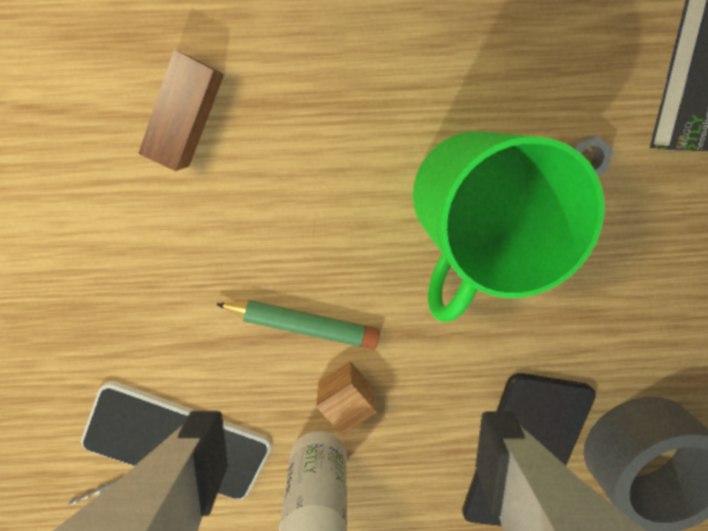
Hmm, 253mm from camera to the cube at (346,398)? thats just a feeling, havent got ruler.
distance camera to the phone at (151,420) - 357mm.
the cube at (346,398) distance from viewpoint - 327mm.
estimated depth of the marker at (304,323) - 325mm.
